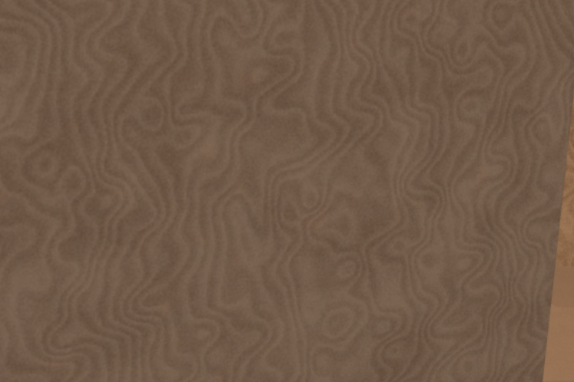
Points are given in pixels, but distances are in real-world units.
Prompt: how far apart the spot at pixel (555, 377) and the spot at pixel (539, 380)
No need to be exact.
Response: 54 cm

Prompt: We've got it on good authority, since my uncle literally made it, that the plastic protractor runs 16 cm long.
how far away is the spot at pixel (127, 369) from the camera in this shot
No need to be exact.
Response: 34 cm

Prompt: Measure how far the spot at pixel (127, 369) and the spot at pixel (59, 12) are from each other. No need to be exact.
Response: 8 cm

